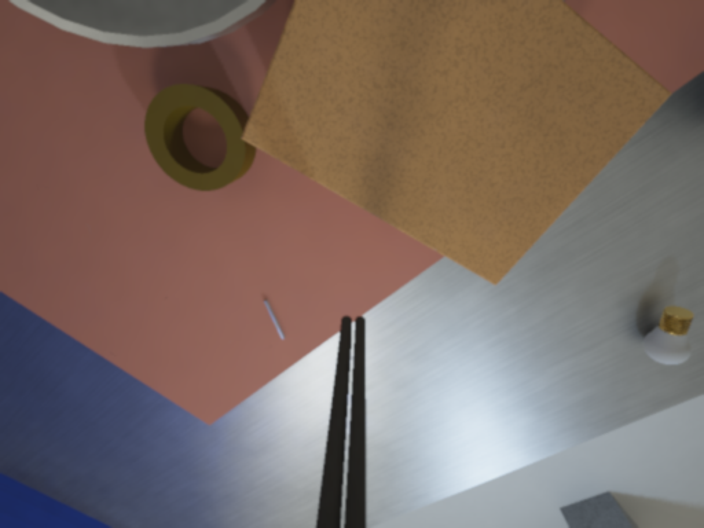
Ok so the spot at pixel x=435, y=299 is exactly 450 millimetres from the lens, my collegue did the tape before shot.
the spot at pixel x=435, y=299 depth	450 millimetres
